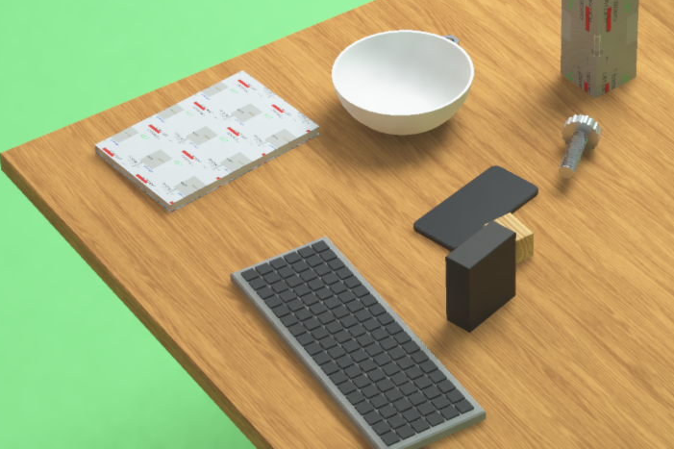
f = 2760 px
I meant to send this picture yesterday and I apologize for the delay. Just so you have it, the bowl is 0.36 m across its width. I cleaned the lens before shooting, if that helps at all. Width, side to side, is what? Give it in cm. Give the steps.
Actual size ≈ 36.0 cm, as given
Answer: 36.0 cm
